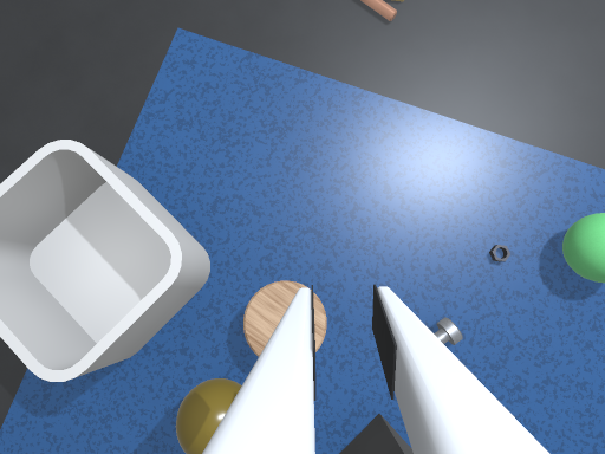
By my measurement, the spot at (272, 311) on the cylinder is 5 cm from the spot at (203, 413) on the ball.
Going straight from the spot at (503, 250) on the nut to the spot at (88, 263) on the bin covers 21 cm.
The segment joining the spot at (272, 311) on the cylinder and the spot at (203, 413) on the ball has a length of 5 cm.
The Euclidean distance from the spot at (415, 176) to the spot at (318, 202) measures 5 cm.
